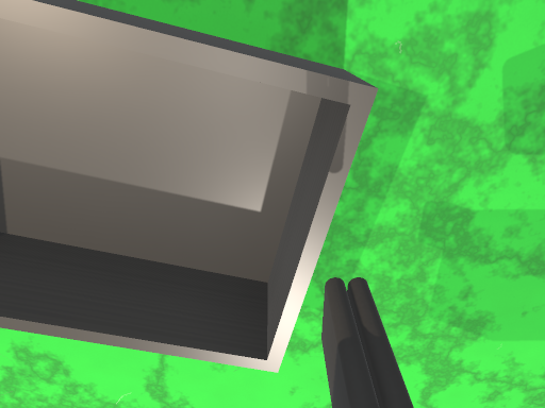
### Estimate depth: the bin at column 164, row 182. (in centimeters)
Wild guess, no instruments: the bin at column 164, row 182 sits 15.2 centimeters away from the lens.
roughly 17 centimeters

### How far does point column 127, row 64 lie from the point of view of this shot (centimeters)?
roughly 14.7 centimeters

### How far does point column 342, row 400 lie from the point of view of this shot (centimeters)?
roughly 6.6 centimeters

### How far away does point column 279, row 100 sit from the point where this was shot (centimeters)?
roughly 15.4 centimeters

